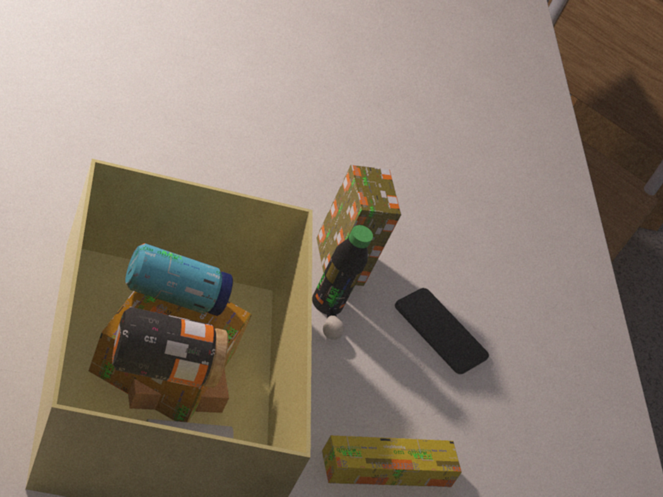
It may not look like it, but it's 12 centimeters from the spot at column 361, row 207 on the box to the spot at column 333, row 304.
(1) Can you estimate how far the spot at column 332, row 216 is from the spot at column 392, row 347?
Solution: It comes to 17 centimeters.
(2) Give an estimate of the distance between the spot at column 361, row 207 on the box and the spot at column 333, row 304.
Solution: 12 centimeters
